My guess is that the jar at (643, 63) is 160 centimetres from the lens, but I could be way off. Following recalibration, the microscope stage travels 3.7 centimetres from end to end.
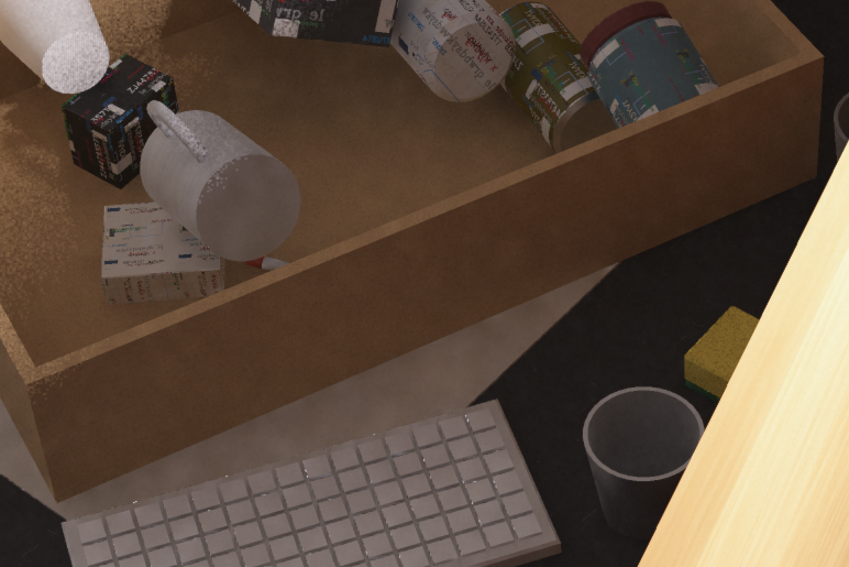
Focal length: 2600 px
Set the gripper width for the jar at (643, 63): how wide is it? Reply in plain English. My estimate is 8 centimetres.
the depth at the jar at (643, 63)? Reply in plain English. Roughly 183 centimetres.
